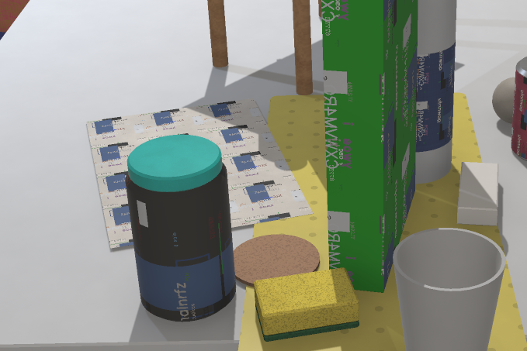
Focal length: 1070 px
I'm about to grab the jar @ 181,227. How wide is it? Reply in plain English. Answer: The jar @ 181,227 measures 0.086 m across.
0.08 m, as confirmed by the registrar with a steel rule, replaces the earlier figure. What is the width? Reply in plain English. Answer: In reality, the jar @ 181,227 is 0.08 m wide.
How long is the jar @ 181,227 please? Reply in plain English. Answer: Along its longest axis, the jar @ 181,227 measures 0.156 m.
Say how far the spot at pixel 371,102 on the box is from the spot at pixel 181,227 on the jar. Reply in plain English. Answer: The Euclidean distance from the spot at pixel 371,102 on the box to the spot at pixel 181,227 on the jar measures 0.181 m.
